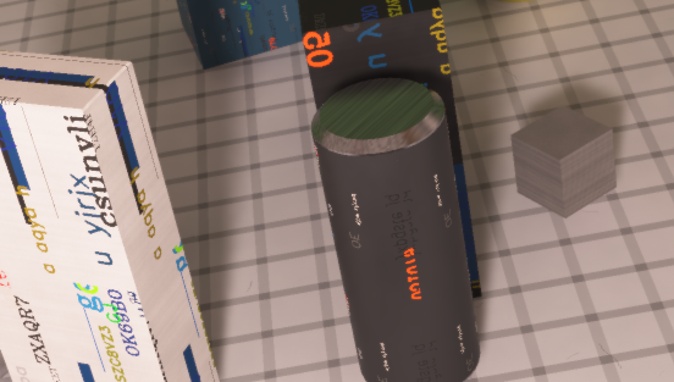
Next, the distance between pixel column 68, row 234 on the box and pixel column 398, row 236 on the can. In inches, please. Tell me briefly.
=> About 5.2 in.
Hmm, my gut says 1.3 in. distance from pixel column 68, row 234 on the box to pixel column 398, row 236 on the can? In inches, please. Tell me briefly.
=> Straight line: 5.2 in.
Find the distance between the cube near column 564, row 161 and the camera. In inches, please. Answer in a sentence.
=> It's roughly 29.2 in from the lens.
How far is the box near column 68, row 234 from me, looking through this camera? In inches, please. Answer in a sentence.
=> Its depth is about 24.5 in.
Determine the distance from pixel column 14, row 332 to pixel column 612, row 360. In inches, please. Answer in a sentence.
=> I'd say 10.2 in.
